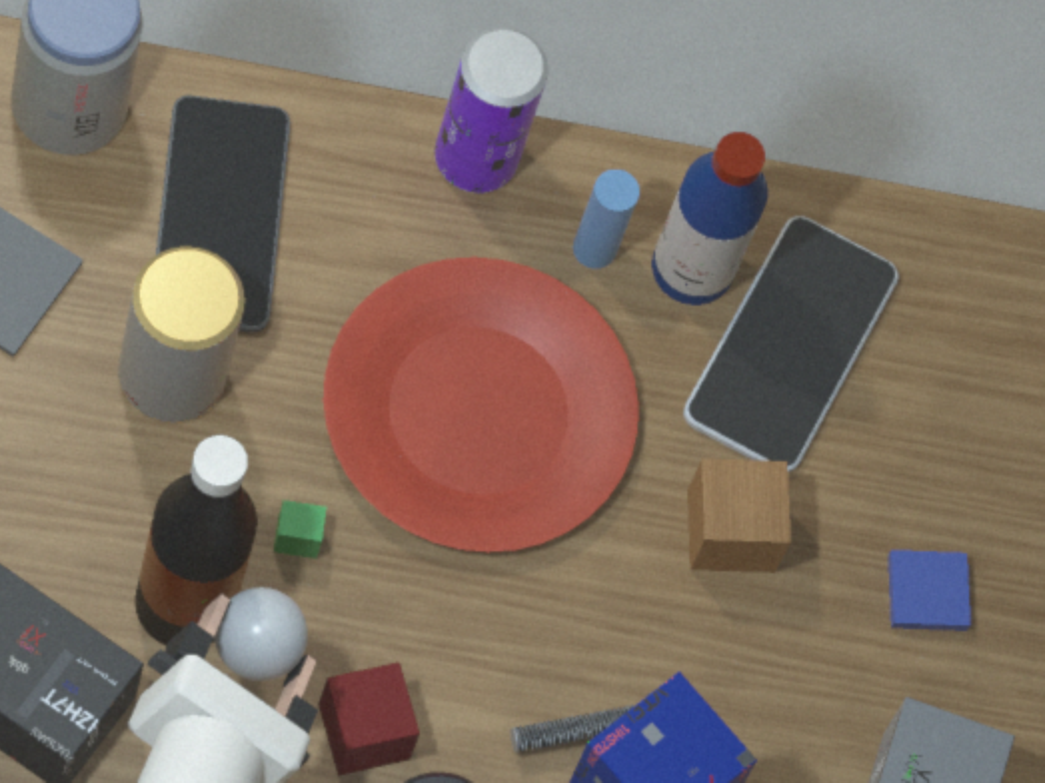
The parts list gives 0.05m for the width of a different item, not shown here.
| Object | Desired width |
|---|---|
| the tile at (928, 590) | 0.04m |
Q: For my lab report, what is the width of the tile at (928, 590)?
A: about 0.05m
